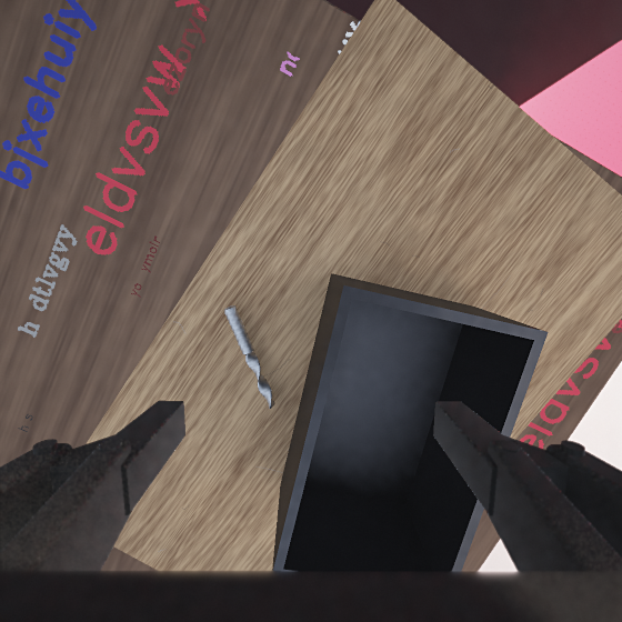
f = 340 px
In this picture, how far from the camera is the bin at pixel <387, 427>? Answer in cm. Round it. 26 centimeters
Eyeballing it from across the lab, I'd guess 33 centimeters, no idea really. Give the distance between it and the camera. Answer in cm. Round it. 26 centimeters
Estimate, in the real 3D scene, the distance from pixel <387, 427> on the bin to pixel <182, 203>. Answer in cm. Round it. 21 centimeters
